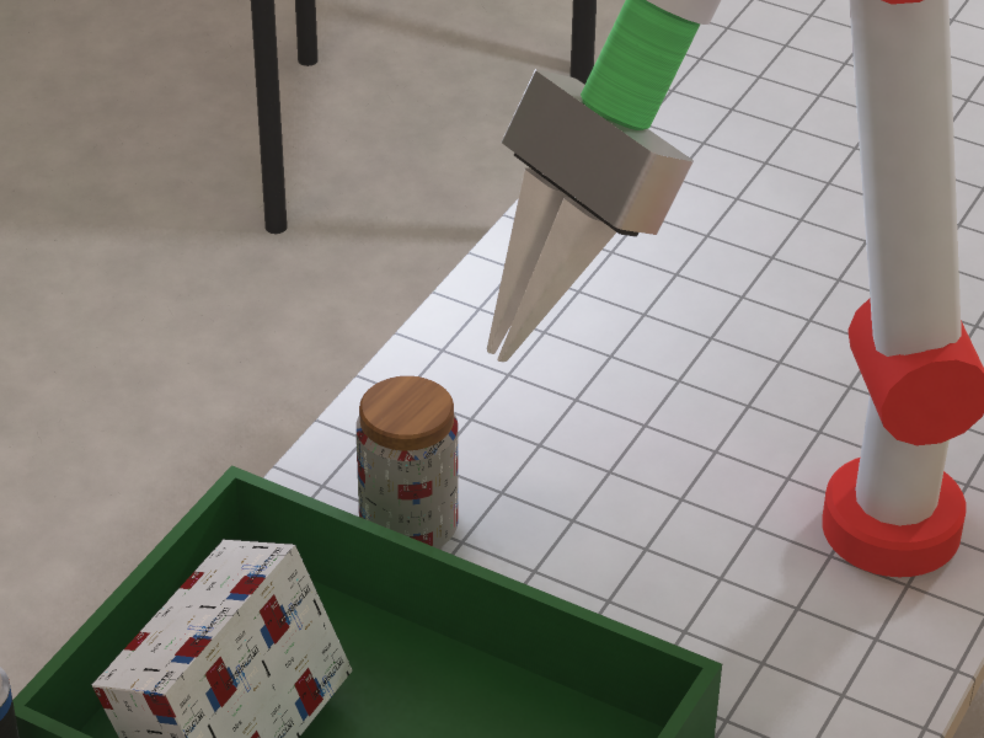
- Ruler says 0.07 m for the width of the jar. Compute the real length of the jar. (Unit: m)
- 0.11 m.
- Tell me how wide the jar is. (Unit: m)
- 0.07 m.
